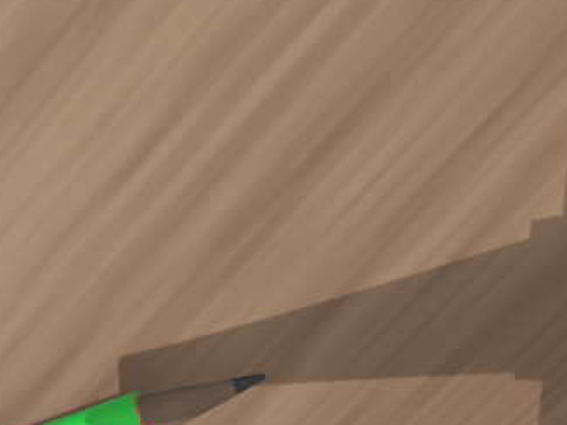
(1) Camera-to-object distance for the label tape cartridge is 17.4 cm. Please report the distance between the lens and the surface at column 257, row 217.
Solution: 14.1 cm.
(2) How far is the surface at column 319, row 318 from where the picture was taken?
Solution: 14.8 cm.
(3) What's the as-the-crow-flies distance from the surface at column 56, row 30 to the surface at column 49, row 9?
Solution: 0.3 cm.
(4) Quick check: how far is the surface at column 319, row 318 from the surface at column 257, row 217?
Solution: 2 cm.
